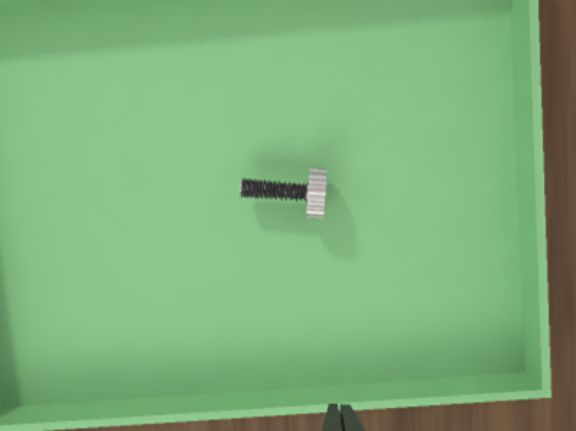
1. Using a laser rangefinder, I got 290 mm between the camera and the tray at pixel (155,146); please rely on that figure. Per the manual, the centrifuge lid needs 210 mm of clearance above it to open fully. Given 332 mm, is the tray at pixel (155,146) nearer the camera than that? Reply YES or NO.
YES
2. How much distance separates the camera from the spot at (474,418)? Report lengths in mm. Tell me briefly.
Along the camera's viewing axis, the spot at (474,418) is 300 mm out.
